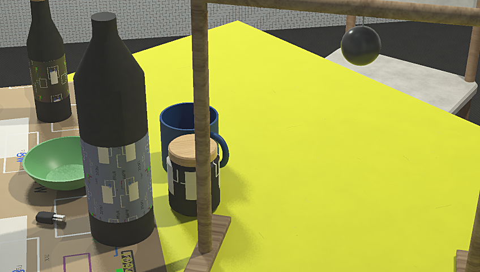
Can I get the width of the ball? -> 4.1 cm
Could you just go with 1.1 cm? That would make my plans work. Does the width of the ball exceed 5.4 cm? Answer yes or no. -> no
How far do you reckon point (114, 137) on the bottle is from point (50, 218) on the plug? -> 19.8 cm
